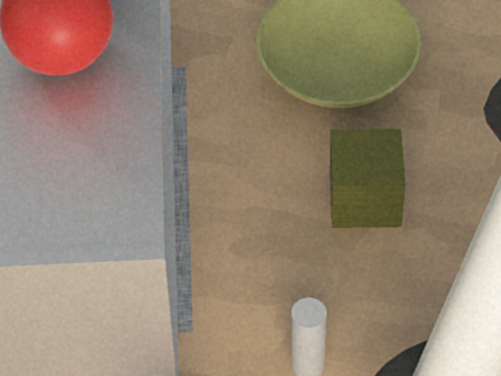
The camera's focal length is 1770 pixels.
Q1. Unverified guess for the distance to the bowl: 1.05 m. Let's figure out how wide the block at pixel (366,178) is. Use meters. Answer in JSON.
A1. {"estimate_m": 0.06}

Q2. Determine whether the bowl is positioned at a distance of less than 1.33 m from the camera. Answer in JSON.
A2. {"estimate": false}

